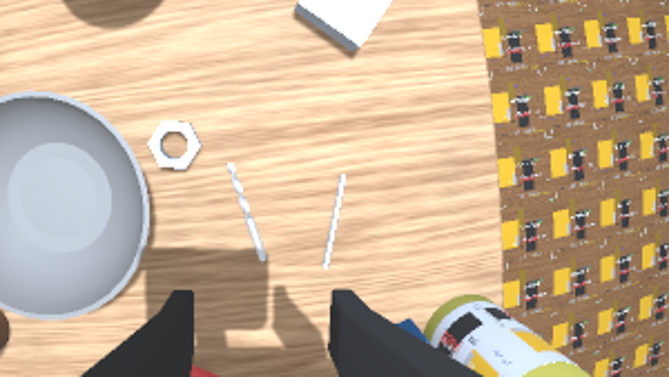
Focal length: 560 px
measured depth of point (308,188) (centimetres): 32.7
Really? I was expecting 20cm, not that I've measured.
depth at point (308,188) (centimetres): 32.7
